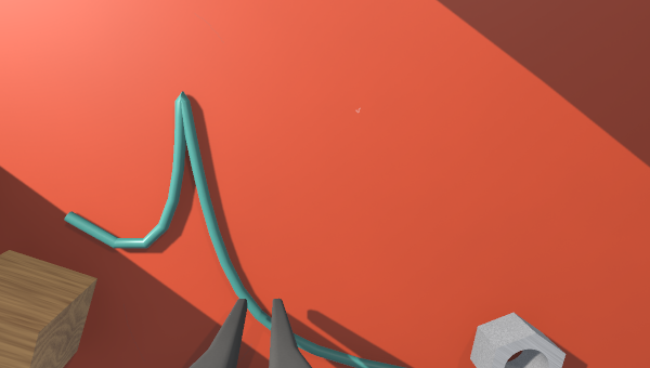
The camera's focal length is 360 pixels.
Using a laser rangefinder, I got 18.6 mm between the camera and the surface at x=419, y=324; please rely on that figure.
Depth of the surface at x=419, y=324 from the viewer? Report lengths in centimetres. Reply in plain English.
Roughly 18.6 cm. The 18.6 mm figure must have the wrong number or unit.
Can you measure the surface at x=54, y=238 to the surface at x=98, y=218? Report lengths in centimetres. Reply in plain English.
It's about 2.4 cm.
